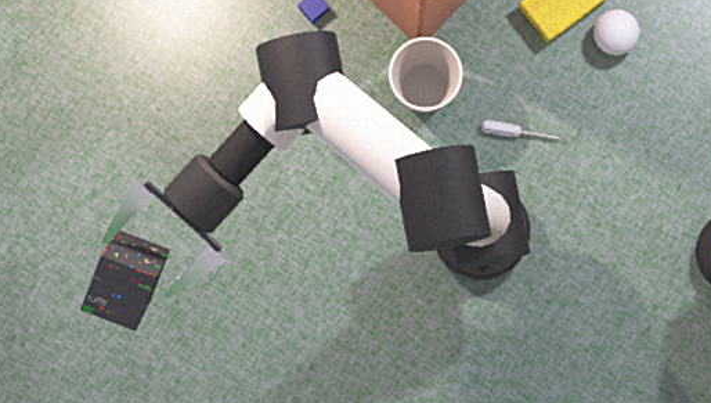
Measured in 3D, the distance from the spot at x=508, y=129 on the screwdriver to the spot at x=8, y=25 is 0.64 m.
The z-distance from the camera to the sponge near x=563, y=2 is 3.51 m.
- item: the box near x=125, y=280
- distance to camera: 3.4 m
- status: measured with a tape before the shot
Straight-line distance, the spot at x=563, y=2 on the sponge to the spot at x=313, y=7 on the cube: 0.34 m.
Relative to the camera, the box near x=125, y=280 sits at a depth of 3.4 m.
